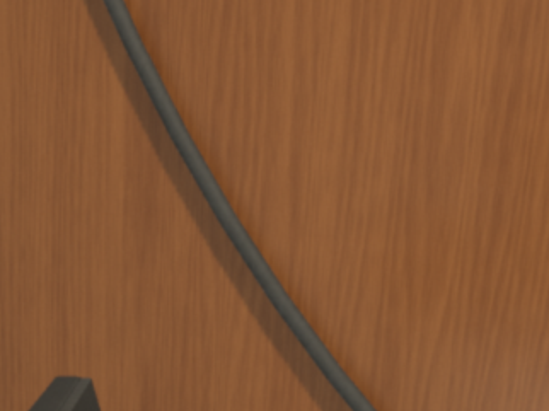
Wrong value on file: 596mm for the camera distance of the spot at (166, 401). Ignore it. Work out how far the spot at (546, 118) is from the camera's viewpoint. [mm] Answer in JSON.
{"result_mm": 187}

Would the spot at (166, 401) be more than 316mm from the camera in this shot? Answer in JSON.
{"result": false}

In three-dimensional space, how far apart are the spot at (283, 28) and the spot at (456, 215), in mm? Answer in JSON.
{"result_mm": 86}

